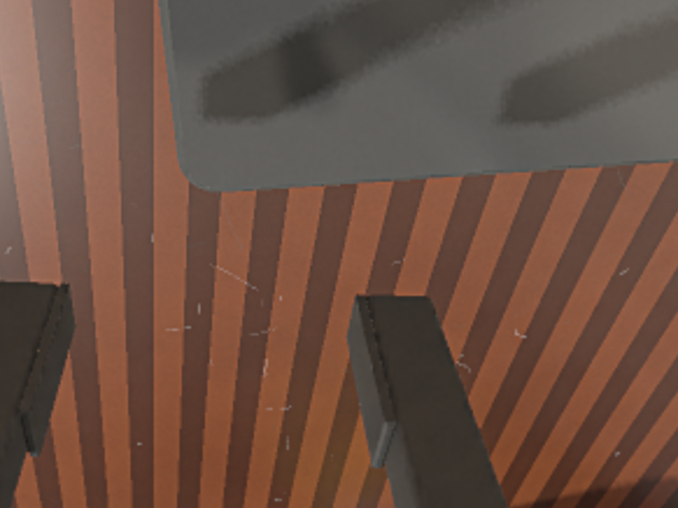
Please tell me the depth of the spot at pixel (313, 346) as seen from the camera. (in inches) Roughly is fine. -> 8 inches
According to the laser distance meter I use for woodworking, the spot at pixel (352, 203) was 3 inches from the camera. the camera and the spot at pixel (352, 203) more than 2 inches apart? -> Yep
